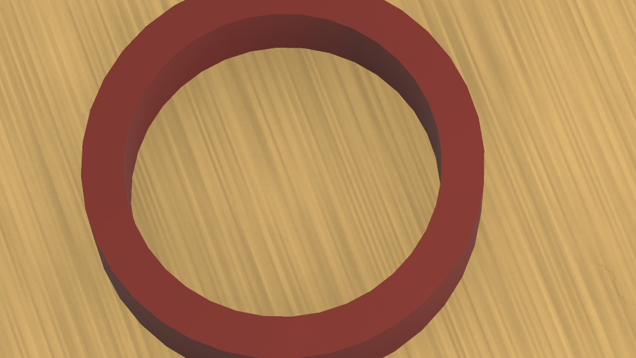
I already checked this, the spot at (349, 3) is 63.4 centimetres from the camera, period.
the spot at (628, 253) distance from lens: 63.8 centimetres.
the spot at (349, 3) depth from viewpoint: 63.4 centimetres.
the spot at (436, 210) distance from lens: 62.1 centimetres.
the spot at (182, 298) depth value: 61.7 centimetres.
